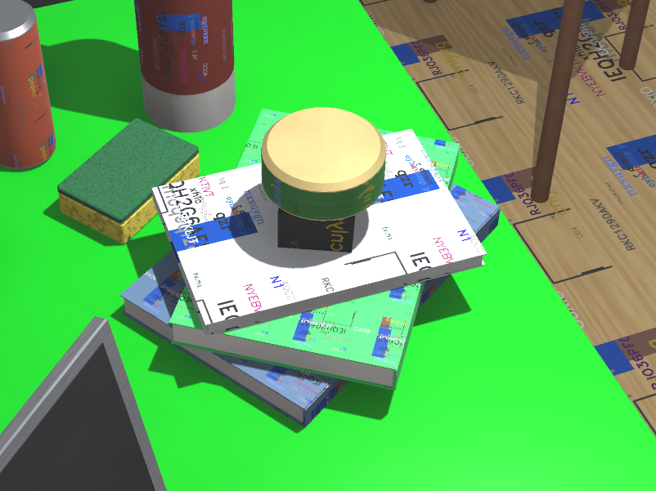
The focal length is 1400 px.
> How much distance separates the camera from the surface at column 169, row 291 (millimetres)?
991mm
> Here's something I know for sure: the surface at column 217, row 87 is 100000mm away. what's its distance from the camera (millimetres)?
About 1116mm, going by the photo. Is 100000mm a typo?
